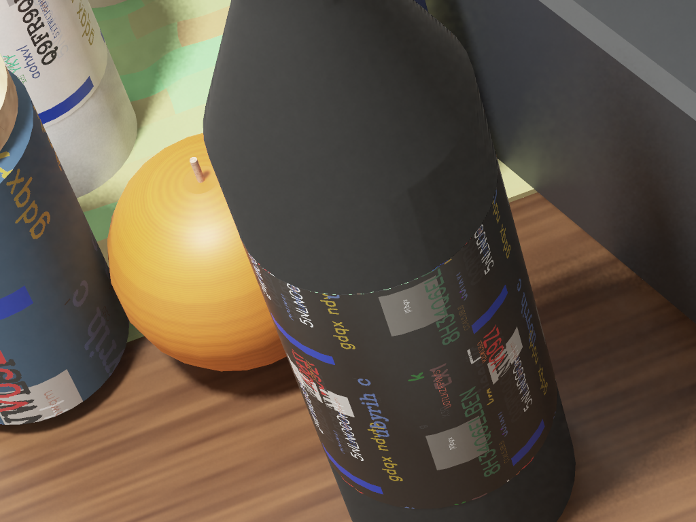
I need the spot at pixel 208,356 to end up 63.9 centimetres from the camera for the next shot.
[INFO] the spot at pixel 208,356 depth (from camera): 88.9 centimetres
